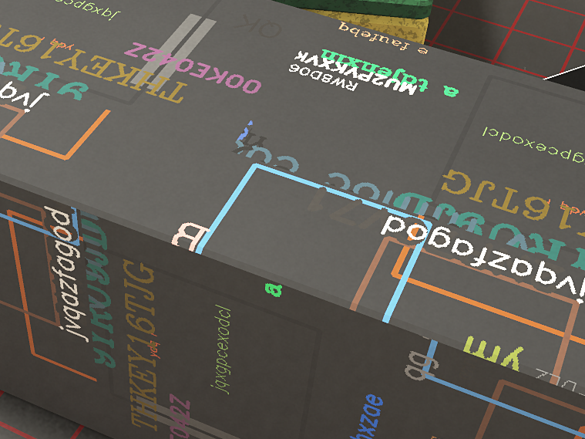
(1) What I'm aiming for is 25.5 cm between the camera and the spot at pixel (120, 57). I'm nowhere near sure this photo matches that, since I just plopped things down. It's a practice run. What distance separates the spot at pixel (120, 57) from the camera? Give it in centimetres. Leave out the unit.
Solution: 19.1
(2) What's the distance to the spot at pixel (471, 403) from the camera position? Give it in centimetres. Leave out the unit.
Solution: 15.6
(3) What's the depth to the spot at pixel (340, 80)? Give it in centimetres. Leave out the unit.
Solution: 19.2
